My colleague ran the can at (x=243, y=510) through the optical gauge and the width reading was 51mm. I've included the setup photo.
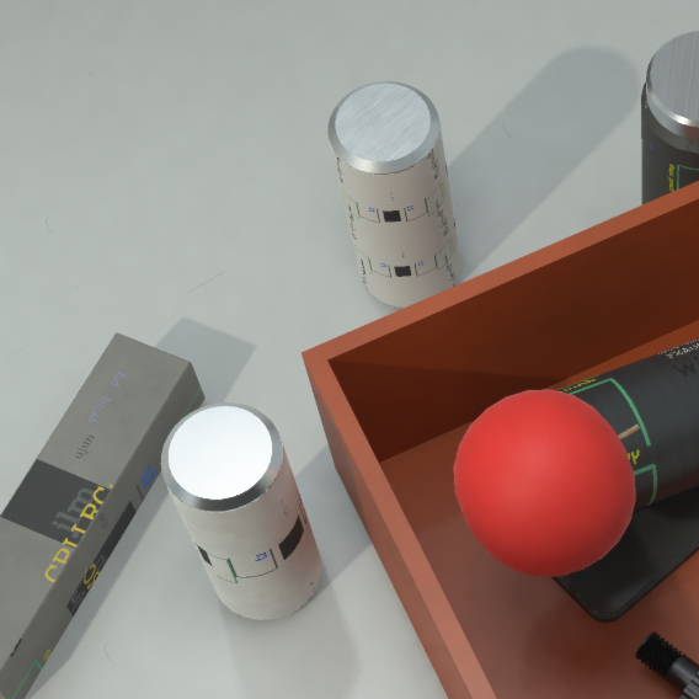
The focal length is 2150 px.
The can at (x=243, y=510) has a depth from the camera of 928mm.
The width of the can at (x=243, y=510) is 51mm.
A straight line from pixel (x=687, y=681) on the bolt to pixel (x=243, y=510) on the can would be 220mm long.
